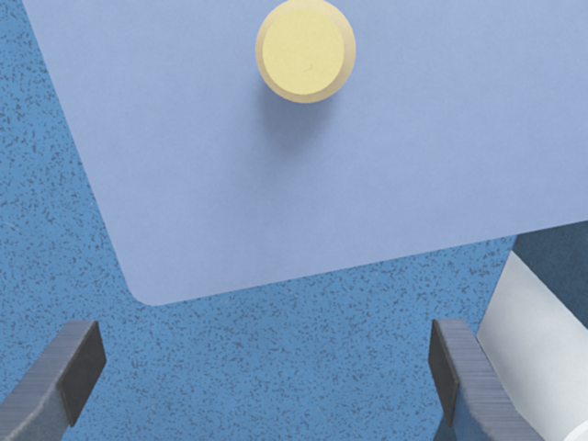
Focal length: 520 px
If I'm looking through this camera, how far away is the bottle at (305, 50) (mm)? 190
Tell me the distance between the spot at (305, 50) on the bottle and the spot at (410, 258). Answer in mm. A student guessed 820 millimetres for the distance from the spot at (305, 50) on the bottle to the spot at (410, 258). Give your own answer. 183
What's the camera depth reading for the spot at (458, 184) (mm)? 317
